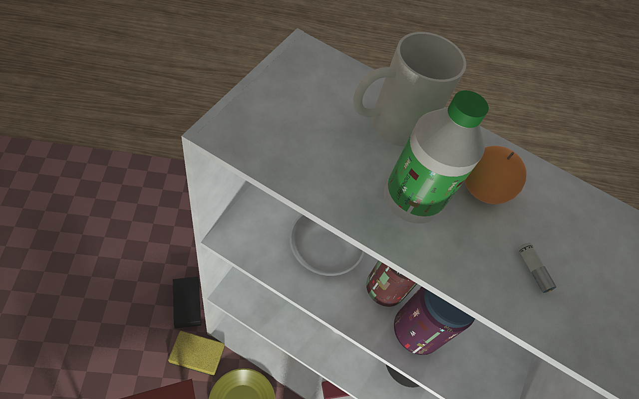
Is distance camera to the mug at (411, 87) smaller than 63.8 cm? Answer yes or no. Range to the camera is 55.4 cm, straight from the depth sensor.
Yes.
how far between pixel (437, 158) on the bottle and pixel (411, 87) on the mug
12.1 cm.
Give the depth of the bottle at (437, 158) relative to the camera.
47.6 cm.
